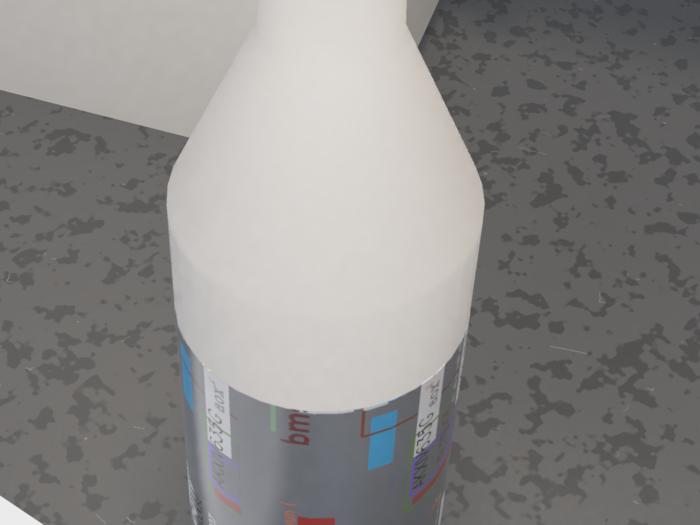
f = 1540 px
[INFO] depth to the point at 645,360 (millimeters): 576
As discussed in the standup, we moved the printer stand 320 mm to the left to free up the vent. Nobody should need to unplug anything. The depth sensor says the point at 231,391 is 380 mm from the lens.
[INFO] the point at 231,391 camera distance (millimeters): 380
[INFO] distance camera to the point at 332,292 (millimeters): 345
